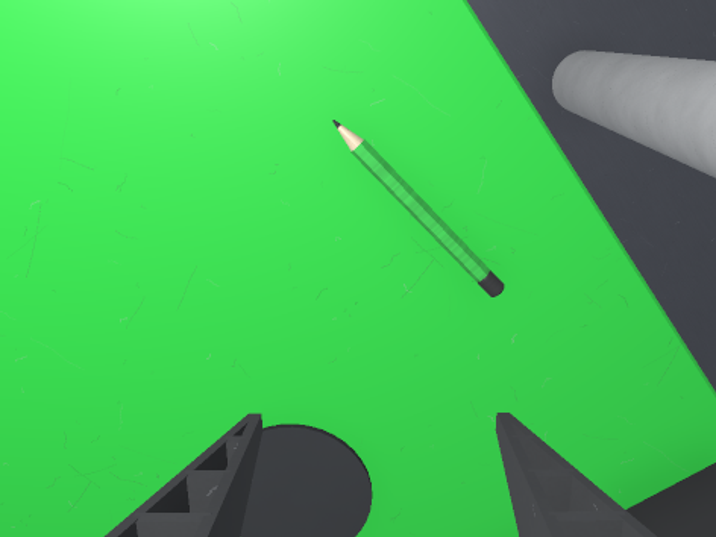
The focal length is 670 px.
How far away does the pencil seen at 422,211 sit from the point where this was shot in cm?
36.2cm
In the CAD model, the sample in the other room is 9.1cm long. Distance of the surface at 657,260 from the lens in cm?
103.9cm
